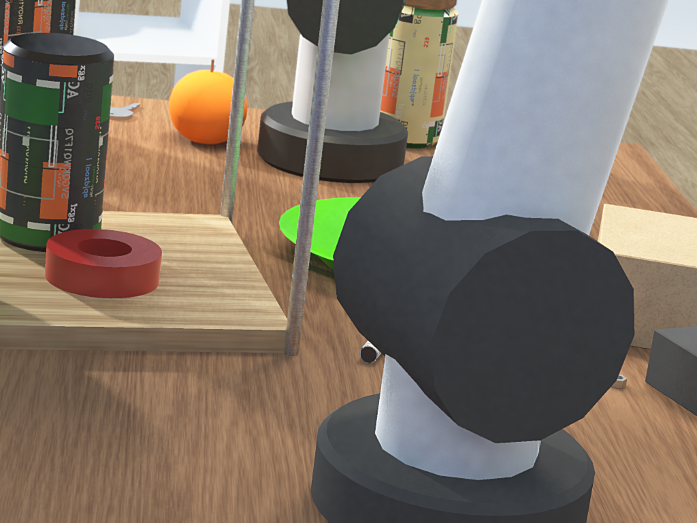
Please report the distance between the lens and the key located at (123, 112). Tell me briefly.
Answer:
The depth is 147.2 cm.
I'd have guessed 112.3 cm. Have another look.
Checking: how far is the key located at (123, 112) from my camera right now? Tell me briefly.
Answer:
Roughly 147.2 cm from the viewpoint.
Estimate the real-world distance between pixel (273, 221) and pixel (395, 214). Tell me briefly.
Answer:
I'd say 44.1 cm.
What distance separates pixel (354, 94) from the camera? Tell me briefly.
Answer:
I'd say 136.8 cm.
